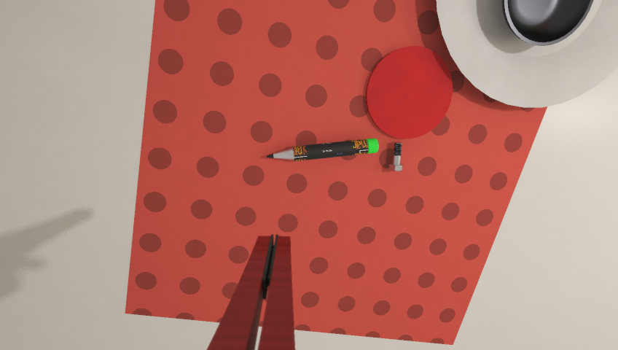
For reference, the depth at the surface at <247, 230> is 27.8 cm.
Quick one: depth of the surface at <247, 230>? 27.8 cm
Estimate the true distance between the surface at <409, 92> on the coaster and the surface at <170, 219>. 23.6 cm
